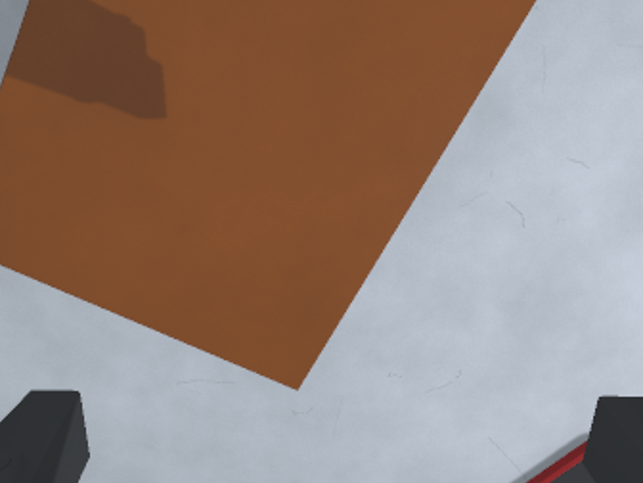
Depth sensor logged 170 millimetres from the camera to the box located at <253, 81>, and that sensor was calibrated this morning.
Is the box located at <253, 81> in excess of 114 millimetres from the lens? yes
